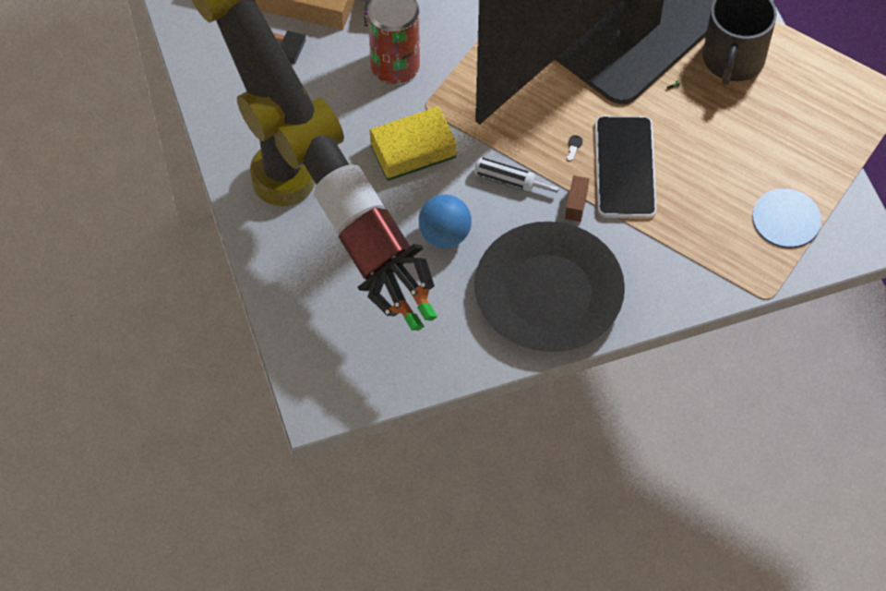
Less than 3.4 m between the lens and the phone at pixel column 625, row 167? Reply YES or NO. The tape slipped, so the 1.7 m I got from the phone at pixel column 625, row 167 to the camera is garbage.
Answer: YES
